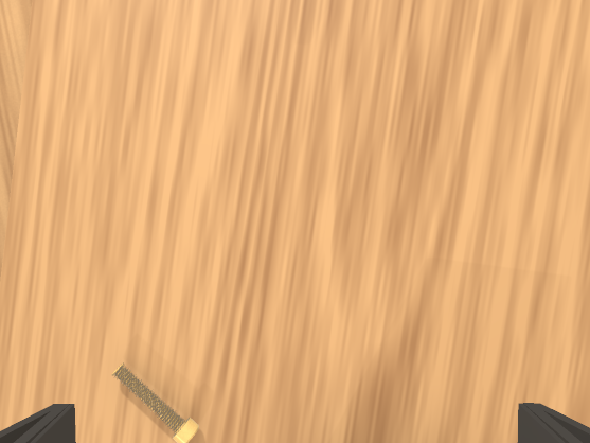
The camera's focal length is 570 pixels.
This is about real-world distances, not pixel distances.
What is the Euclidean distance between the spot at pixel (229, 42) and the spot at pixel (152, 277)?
About 88 mm.
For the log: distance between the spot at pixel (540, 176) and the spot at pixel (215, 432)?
About 147 mm.
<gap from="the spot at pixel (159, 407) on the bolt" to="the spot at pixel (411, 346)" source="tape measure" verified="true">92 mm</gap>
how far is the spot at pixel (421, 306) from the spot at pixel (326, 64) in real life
About 92 mm.
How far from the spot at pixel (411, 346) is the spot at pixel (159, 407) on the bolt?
92 mm.
